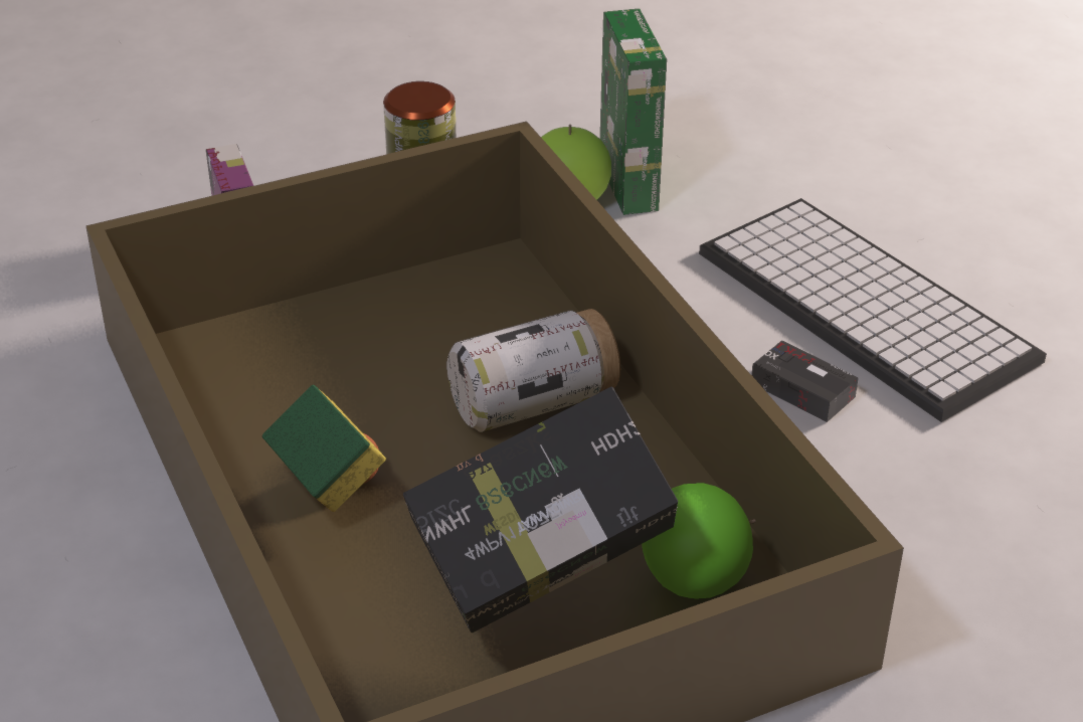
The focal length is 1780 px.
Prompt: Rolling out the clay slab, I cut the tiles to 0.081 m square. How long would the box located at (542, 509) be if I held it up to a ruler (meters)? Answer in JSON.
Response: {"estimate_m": 0.163}

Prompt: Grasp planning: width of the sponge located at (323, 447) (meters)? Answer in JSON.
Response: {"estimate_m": 0.057}

